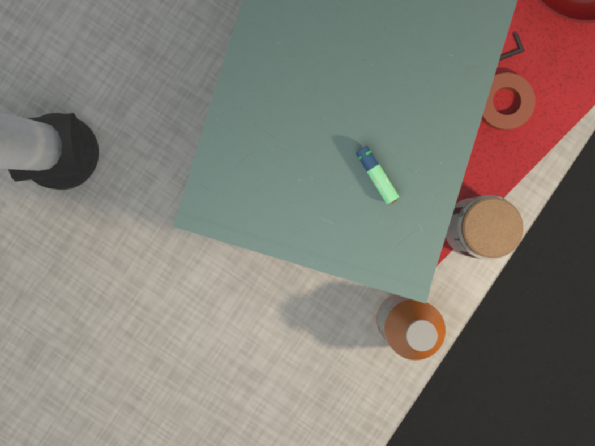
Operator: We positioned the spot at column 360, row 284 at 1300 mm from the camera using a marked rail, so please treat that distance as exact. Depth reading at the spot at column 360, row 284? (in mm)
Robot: 1300 mm.
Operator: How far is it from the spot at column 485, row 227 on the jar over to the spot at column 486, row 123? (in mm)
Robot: 176 mm.
